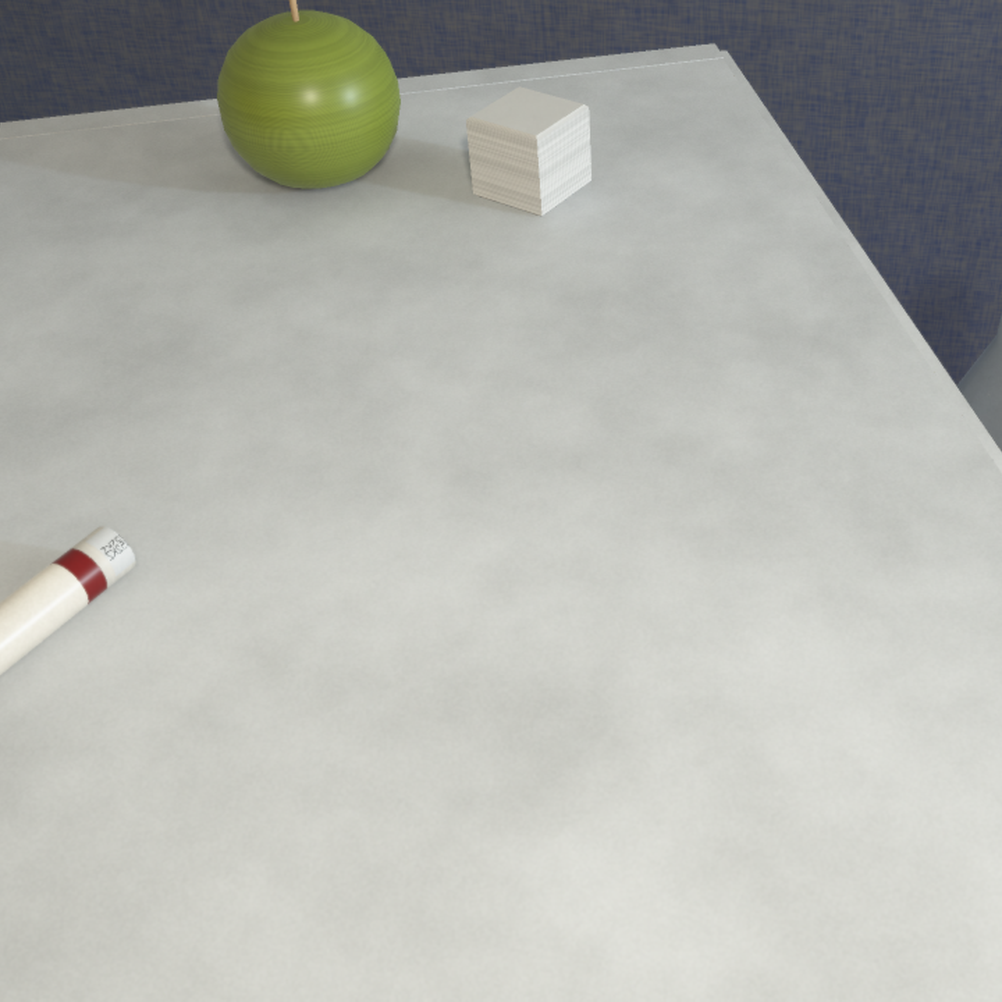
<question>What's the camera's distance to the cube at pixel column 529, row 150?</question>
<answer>51.3 cm</answer>
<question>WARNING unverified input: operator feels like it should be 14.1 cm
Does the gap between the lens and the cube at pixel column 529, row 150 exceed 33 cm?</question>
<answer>Yep</answer>
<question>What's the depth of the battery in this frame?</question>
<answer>36 cm</answer>
